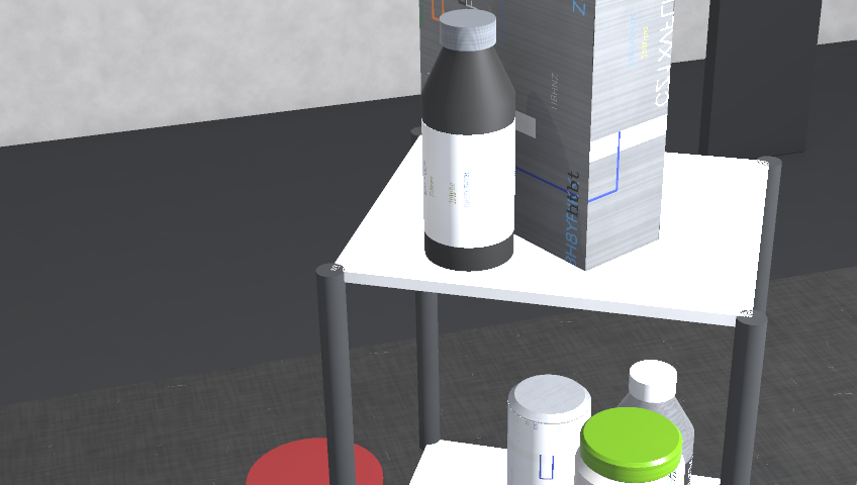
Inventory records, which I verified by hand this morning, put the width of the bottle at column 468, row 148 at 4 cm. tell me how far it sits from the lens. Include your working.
Physical size = 4.0 cm (your figure)
Edges: (421, 140), (514, 140)
Size in the image = 514 - 421 = 93 px
Focal length ≈ 1390 px
Depth = focal length · physical size / size in the image = 1390 · 4.0 / 93 = 59.8 cm
